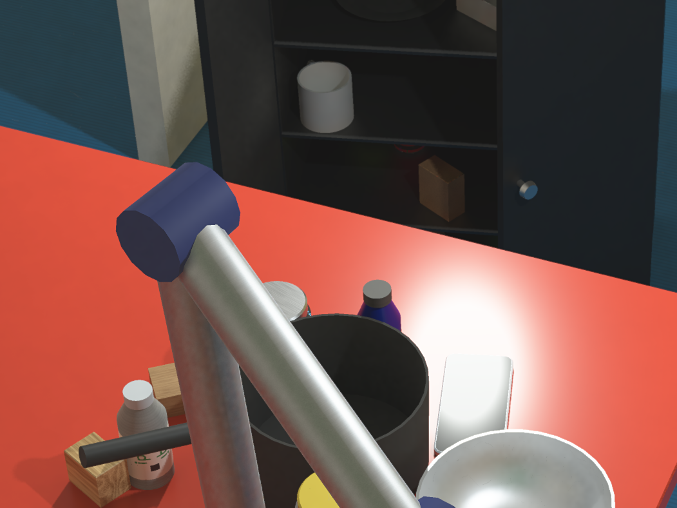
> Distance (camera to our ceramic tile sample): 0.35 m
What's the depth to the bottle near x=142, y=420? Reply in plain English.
It's about 2.23 m away.
